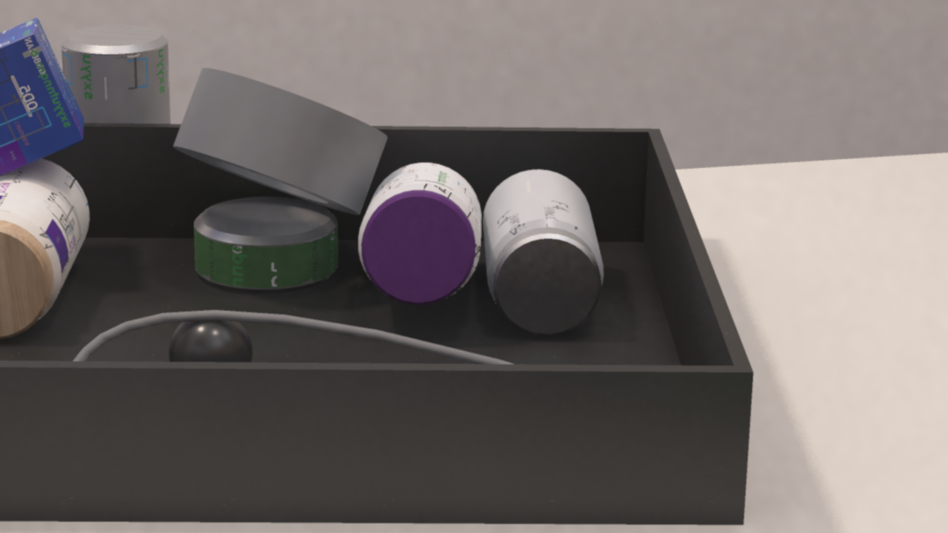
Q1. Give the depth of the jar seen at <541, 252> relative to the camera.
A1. 115 cm.

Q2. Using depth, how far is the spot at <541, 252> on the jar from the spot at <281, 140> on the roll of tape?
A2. 16 cm.

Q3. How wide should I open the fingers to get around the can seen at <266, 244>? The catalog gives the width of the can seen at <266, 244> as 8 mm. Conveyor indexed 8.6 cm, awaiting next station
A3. About 8 cm, going by the photo. Is 8 mm a typo?

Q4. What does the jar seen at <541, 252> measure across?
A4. 6 cm.

